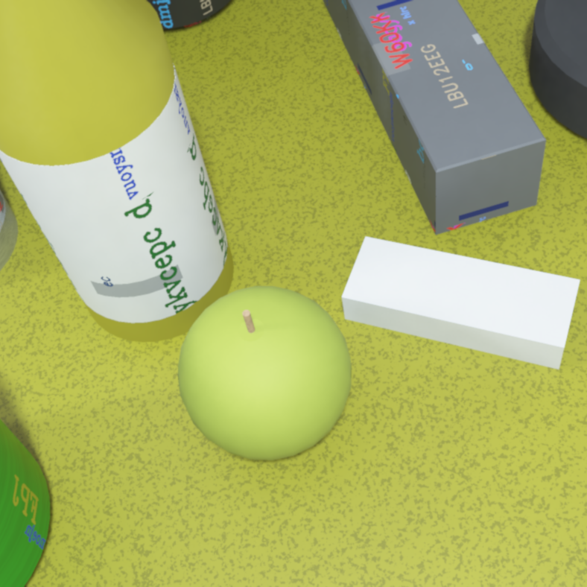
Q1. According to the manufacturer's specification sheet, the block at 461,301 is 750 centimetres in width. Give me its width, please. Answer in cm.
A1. About 3 centimetres, going by the photo. Is 750 centimetres a typo?

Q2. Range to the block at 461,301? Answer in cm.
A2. 33 centimetres

